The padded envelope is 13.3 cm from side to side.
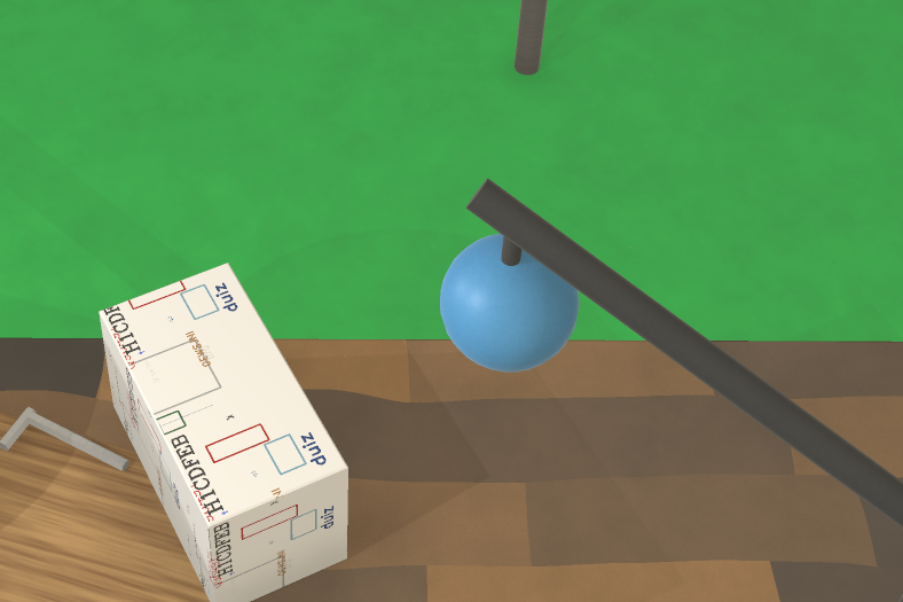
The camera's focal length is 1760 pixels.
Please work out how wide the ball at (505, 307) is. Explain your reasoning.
Distance from the camera ≈ 33.0 cm
Opposite edges: (448, 269), (559, 350)
Span in the image = √((559 - 448)² + (350 - 269)²) = 137 px
Real span = distance from the camera · span in the image / focal length = 33.0 · 137 / 1760 = 2.6 cm
